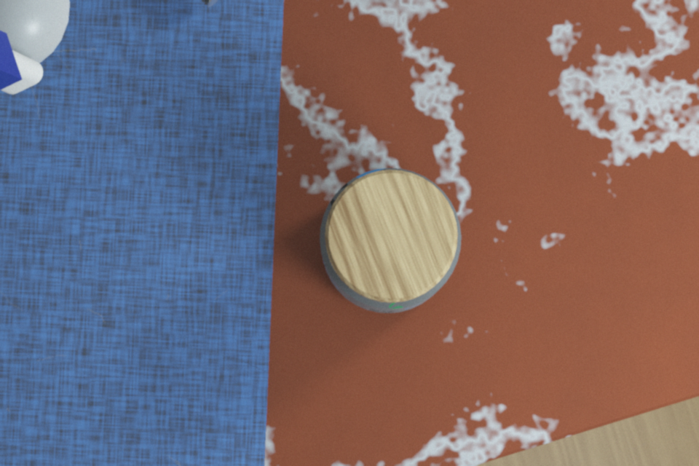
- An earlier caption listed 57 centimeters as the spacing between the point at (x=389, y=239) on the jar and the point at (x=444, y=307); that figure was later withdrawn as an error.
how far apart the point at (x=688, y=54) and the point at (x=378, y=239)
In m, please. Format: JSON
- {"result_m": 0.247}
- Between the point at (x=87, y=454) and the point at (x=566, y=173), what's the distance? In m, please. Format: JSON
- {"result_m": 0.336}
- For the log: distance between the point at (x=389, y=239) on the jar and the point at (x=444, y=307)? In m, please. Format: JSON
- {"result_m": 0.109}
